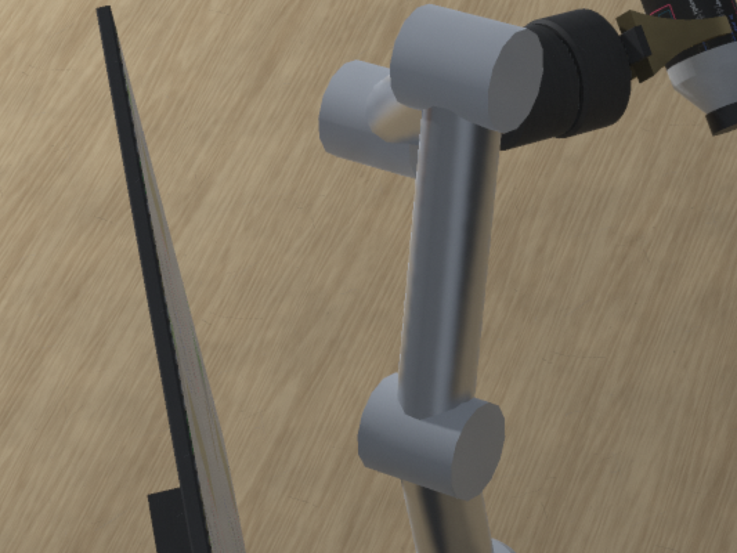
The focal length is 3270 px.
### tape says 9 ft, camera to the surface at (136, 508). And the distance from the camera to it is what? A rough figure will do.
9 ft

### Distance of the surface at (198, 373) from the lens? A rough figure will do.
About 8 ft

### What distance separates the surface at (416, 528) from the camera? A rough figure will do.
About 8 ft

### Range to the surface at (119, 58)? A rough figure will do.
About 8 ft

